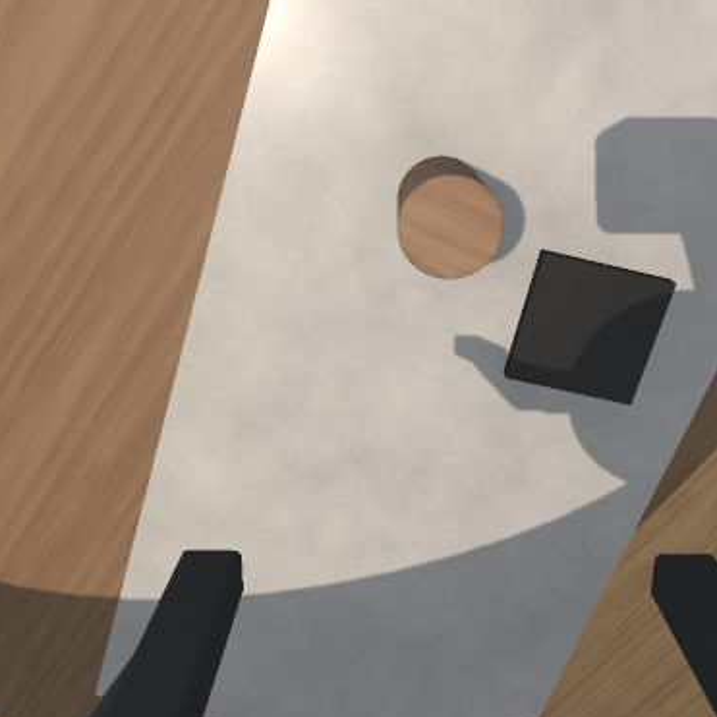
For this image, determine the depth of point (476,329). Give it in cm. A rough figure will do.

34 cm.

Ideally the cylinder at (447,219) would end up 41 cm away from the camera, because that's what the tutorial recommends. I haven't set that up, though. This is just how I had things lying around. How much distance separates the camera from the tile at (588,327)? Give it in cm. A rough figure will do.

33 cm.

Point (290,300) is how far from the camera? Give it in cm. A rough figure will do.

34 cm.

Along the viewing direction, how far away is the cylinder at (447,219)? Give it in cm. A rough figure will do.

26 cm.

